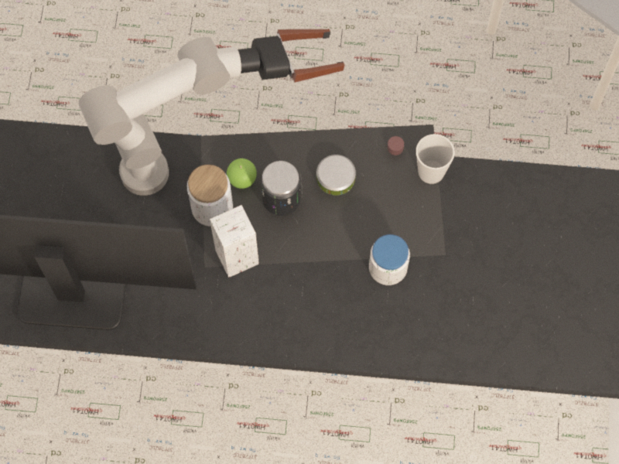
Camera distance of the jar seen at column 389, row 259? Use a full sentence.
The distance from the camera to the jar seen at column 389, row 259 is 2.91 m.
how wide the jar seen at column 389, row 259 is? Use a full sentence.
The true width of the jar seen at column 389, row 259 is 0.08 m.
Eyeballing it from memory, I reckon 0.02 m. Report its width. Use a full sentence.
The span of the jar seen at column 389, row 259 from edge to edge is 0.08 m.
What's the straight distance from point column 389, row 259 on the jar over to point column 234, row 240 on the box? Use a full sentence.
Going straight from point column 389, row 259 on the jar to point column 234, row 240 on the box covers 0.33 m.
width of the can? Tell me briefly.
The can measures 0.08 m across.
